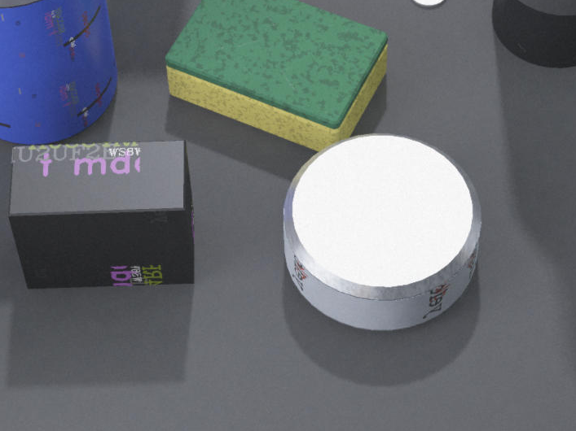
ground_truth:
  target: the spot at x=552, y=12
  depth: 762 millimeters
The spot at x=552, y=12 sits 762 millimeters from the camera.
